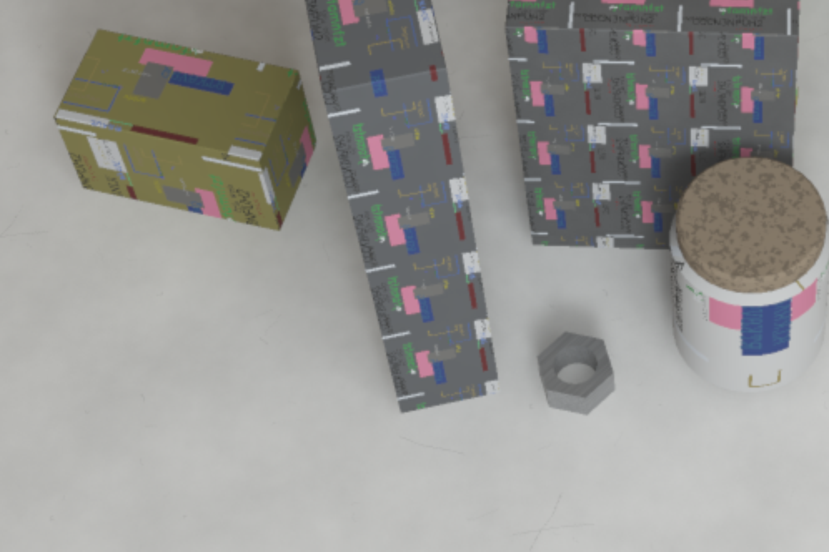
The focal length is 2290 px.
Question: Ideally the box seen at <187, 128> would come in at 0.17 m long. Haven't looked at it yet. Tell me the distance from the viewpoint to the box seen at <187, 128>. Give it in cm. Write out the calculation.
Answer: True size: about 14.6 cm
Edge pixels: (62, 101), (311, 155)
Apparent size = sqrt((311 - 62)^2 + (155 - 101)^2) = 255 px
Depth = focal length * true size / apparent size = 2290 * 14.6 / 255 = 131.1 cm
